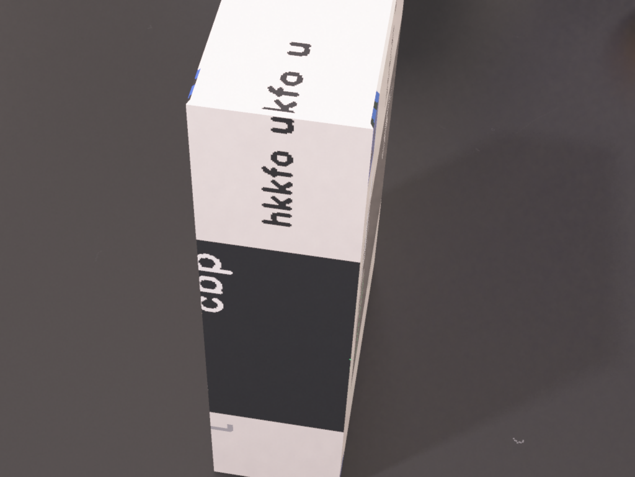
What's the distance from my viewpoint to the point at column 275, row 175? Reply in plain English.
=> About 24.9 cm from the camera.
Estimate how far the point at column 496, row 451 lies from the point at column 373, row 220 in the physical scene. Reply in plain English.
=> approx 9.4 cm
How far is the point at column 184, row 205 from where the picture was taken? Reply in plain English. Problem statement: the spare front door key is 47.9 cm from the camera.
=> That's 43.3 cm.
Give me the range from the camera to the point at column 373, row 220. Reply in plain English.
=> 33.1 cm, roughly.
